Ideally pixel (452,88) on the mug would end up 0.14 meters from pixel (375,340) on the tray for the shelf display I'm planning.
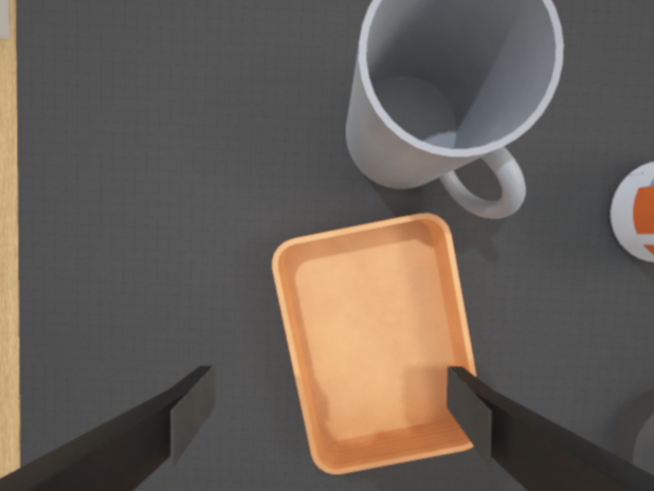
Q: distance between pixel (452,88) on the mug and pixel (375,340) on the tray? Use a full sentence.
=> Measured point to point, pixel (452,88) on the mug and pixel (375,340) on the tray are 0.186 meters apart.
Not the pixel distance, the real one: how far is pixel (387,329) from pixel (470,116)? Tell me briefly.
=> Straight-line distance, pixel (387,329) to pixel (470,116): 0.158 meters.
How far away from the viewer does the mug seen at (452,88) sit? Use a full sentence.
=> In camera coordinates, the mug seen at (452,88) has a depth of 0.228 meters.
